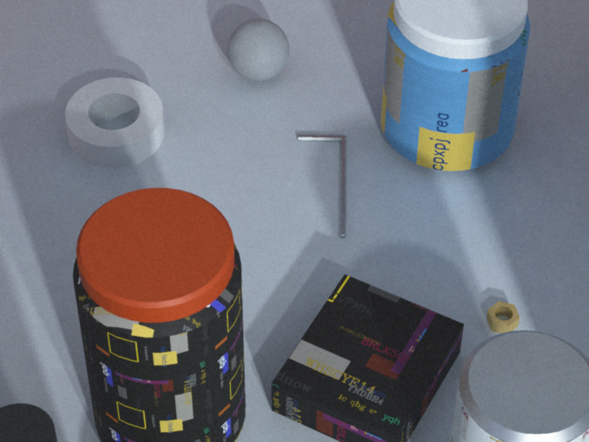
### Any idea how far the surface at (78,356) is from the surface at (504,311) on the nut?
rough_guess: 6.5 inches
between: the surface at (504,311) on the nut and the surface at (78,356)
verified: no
Roughly 9.5 inches.

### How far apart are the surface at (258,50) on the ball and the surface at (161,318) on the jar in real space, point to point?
Roughly 12.3 inches.

